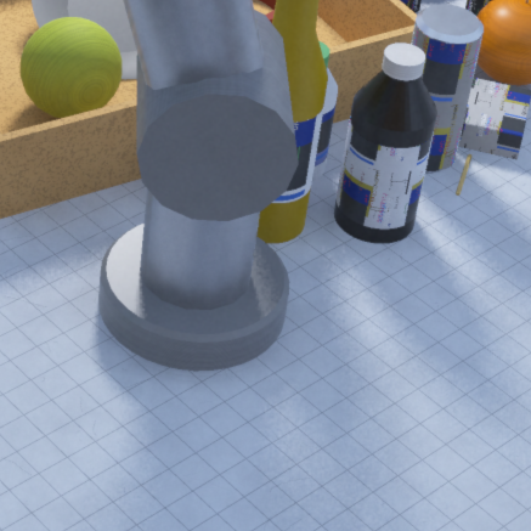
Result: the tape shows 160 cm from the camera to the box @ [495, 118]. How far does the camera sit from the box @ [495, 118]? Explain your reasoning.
Distance = 160.0 cm (as stated)
There's nothing to calculate: the depth is 160.0 cm.
